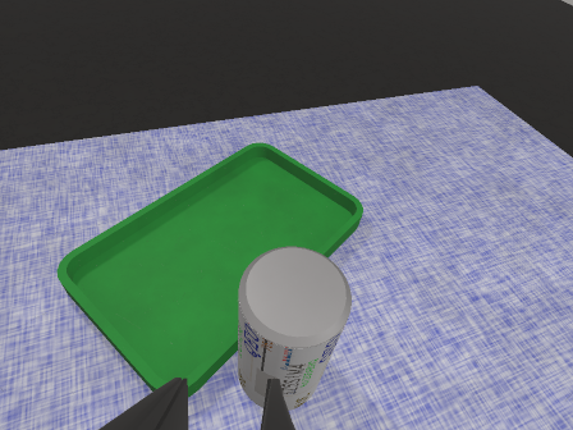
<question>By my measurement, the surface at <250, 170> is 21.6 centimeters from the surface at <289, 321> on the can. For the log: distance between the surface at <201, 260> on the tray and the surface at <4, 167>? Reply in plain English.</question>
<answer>Straight-line distance, the surface at <201, 260> on the tray to the surface at <4, 167>: 20.2 centimeters.</answer>
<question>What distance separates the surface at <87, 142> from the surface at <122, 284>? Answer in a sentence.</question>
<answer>The 3D distance between the surface at <87, 142> and the surface at <122, 284> comes to 17.1 centimeters.</answer>
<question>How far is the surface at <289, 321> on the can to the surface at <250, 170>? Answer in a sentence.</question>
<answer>The segment joining the surface at <289, 321> on the can and the surface at <250, 170> has a length of 21.6 centimeters.</answer>
